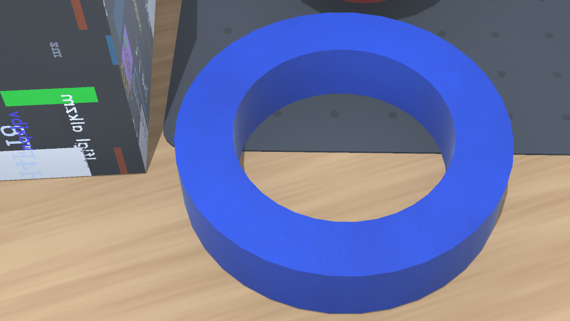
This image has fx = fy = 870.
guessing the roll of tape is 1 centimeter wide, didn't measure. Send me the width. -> 11.2 centimeters
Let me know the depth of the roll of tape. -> 26.9 centimeters
